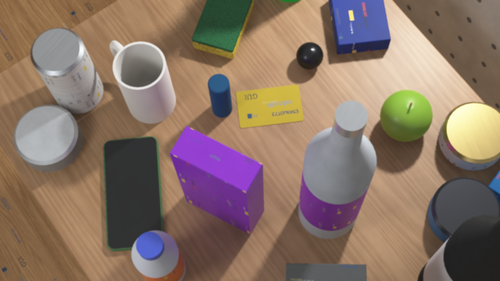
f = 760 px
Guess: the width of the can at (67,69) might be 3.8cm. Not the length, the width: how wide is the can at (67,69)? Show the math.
Distance from the camera ≈ 93.7 cm
Endpoints: (44, 82), (91, 59)
Size in pixels = √((91 − 44)² + (82 − 59)²) = 52 px
Physical size = distance from the camera × size in pixels ÷ focal length = 93.7 × 52 ÷ 760 = 6.4 cm
